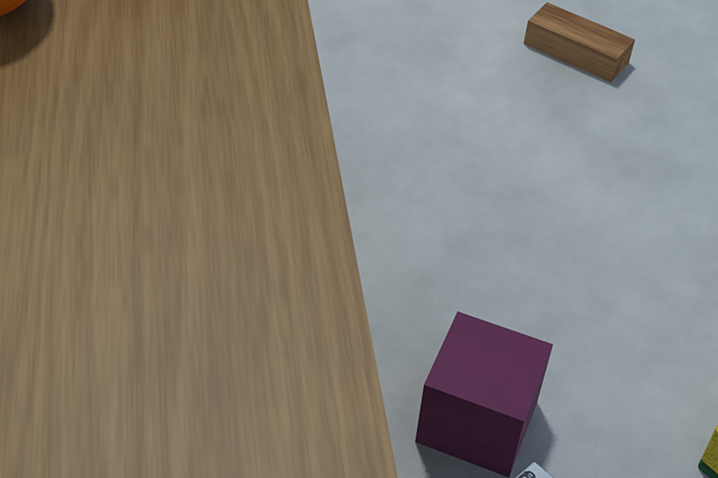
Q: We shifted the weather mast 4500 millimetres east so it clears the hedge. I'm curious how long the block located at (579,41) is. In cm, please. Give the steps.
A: Distance ≈ 80.2 cm
Edge pixels: (528, 20), (628, 63)
Span in pixels = √((628 - 528)² + (63 - 20)²) = 109 px
Focal length ≈ 1210 px
Actual span = distance × span in pixels / focal length = 80.2 × 109 / 1210 = 7.2 cm
